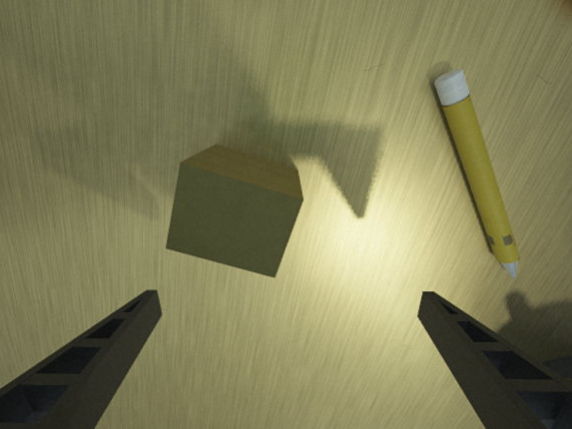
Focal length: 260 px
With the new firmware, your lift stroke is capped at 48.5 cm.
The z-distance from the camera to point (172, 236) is 9.2 cm.
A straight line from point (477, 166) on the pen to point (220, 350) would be 18.4 cm long.
